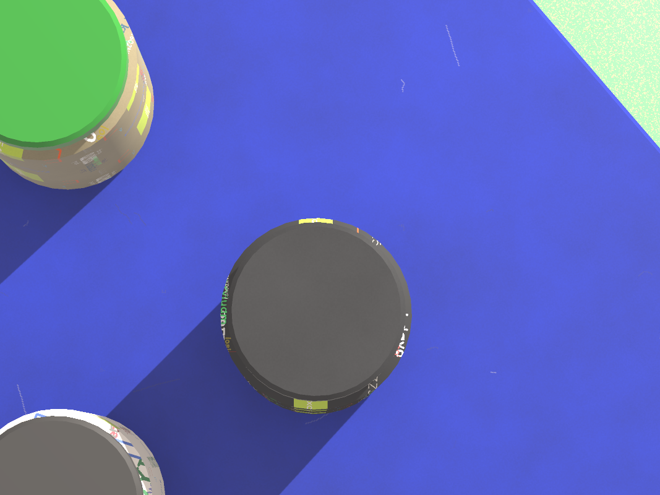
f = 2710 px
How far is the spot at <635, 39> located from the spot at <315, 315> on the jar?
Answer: 111.9 centimeters
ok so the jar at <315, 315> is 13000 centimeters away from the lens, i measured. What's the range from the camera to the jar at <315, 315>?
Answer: It looks closer to 109.9 centimeters, so I'd double-check that 13000 centimeters.
